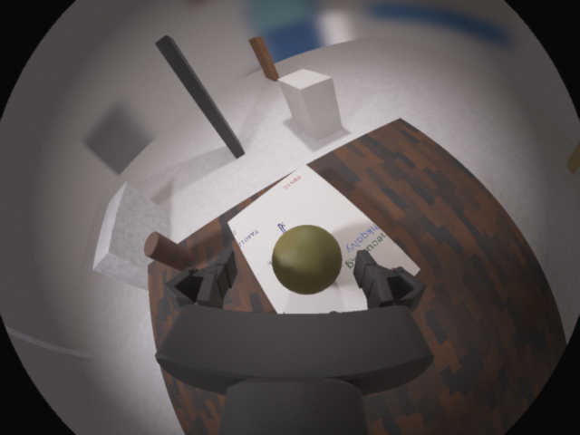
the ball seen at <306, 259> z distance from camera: 0.122 metres
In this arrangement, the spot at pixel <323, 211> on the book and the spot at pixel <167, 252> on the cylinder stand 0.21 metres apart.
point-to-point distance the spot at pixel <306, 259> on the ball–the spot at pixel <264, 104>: 2.445 metres
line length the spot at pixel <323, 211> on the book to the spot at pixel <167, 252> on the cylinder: 0.21 metres
